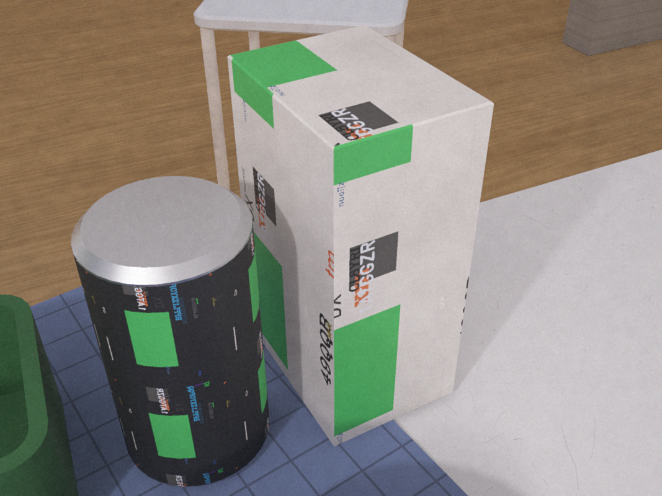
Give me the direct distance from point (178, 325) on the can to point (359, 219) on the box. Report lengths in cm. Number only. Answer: 7.4
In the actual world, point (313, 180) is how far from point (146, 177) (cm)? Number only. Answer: 169.4
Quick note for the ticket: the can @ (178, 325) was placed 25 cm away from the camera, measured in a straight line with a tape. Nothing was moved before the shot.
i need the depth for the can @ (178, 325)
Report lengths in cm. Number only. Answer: 25
